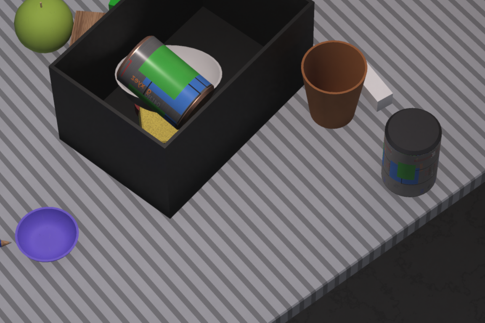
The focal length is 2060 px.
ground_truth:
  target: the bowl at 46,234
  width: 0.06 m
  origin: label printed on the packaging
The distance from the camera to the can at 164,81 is 1.9 m.
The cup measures 0.06 m across.
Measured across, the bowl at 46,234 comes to 0.06 m.
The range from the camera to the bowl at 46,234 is 1.97 m.
